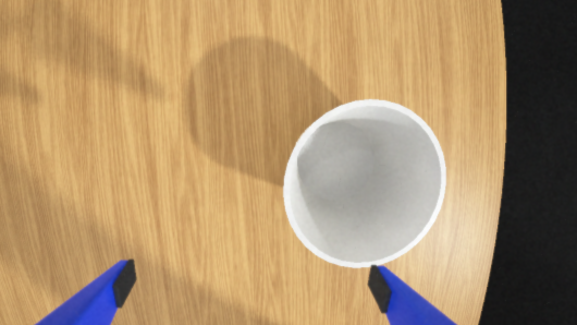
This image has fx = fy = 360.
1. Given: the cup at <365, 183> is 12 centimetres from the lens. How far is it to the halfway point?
6 centimetres.
